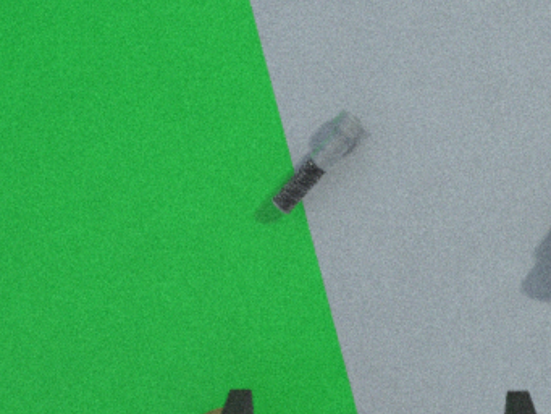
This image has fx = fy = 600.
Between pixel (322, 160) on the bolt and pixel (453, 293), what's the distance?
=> Approximately 61 millimeters
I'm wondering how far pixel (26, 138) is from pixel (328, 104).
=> Approximately 116 millimeters
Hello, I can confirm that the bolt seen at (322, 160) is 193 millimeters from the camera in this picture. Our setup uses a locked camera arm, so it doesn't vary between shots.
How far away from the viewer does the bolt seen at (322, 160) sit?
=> 193 millimeters
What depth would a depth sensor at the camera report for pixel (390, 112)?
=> Approximately 195 millimeters
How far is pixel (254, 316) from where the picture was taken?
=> Approximately 212 millimeters
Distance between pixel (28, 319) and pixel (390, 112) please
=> Approximately 155 millimeters
